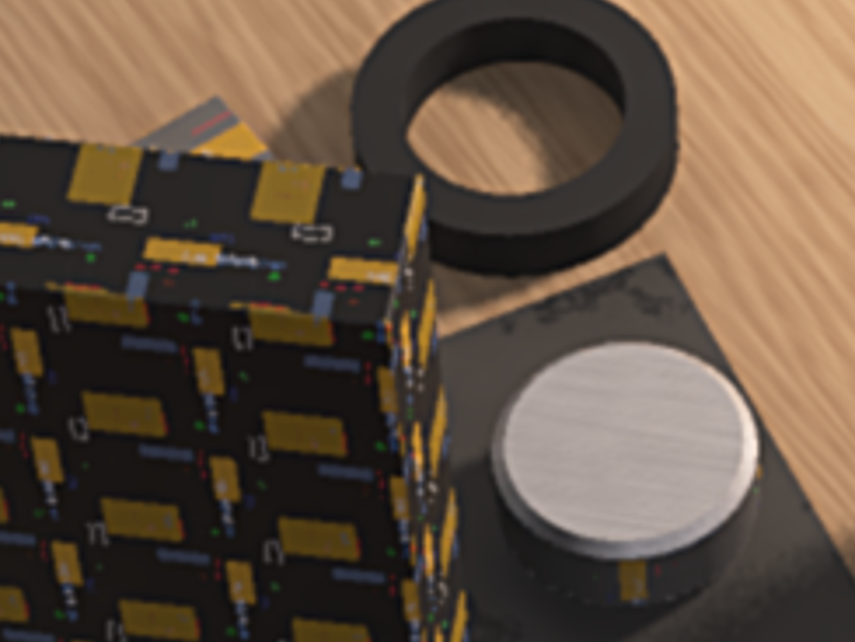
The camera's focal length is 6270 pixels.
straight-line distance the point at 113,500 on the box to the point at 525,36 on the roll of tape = 0.39 meters
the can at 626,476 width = 0.08 meters
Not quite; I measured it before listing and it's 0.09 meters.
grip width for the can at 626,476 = 0.09 meters
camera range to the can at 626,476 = 2.18 meters
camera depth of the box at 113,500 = 1.95 meters
